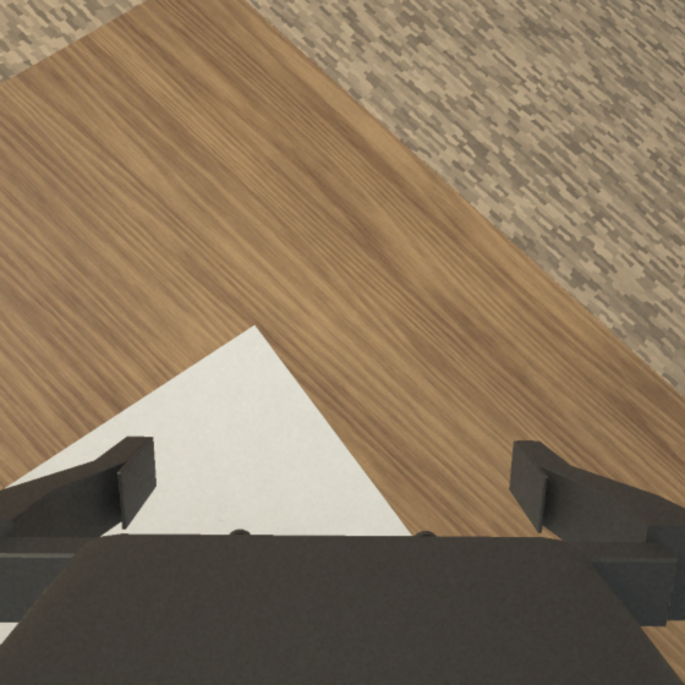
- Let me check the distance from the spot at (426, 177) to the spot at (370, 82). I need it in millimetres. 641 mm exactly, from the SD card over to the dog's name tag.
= 1249
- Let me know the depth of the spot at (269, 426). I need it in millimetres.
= 226
